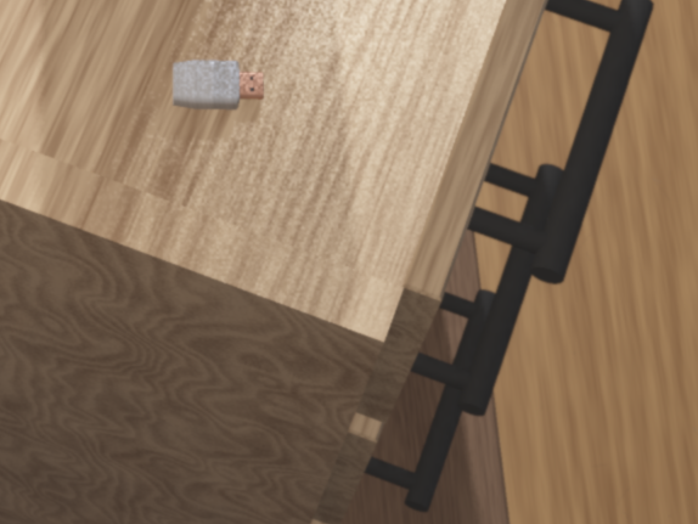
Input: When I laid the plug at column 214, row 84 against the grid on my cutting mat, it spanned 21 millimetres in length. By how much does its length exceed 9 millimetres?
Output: 12 millimetres
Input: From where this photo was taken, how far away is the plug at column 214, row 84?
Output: 489 millimetres
